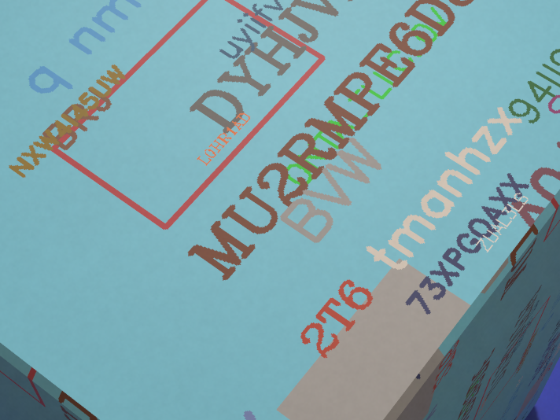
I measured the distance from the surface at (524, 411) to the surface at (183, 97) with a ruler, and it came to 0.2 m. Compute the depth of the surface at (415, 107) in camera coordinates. Around 0.15 m.
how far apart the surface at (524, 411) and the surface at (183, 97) 0.2 m.
